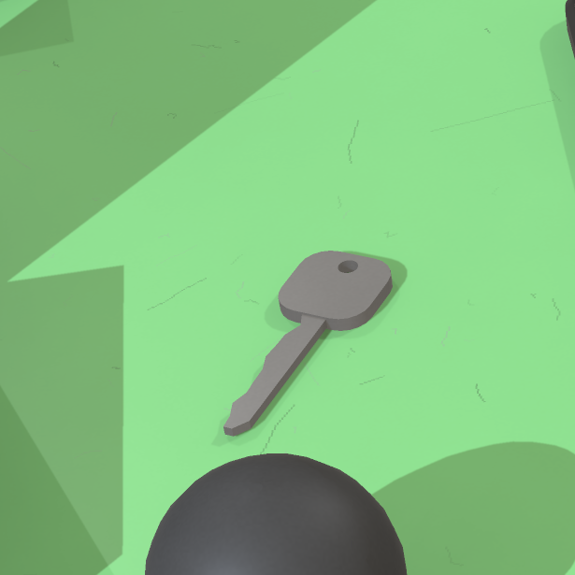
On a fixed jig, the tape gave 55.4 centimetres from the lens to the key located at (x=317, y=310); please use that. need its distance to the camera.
55.4 centimetres.
